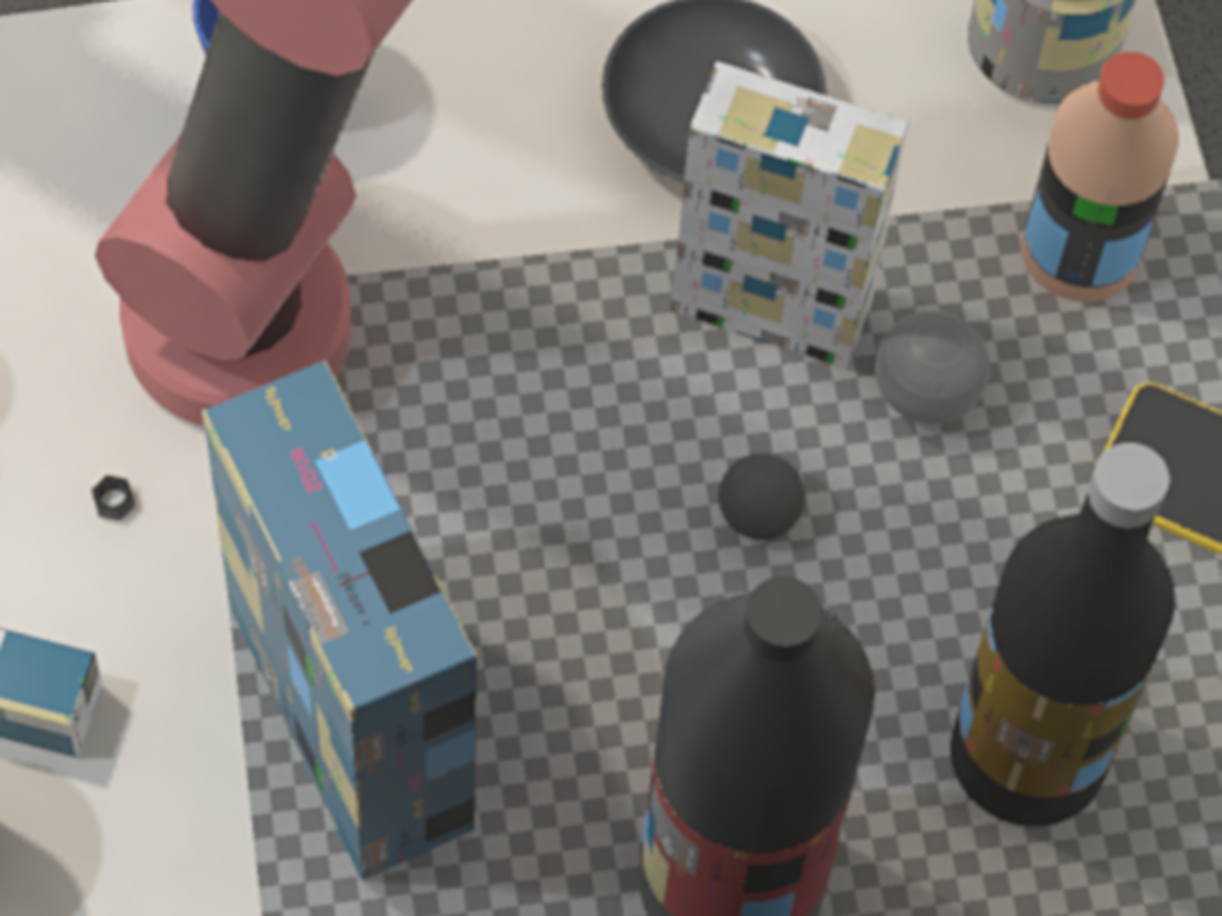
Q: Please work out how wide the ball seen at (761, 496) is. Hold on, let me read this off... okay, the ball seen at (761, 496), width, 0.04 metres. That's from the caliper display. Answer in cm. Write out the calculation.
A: Actual size: about 4.0 cm (from the question)
So the width is 4.0 cm.
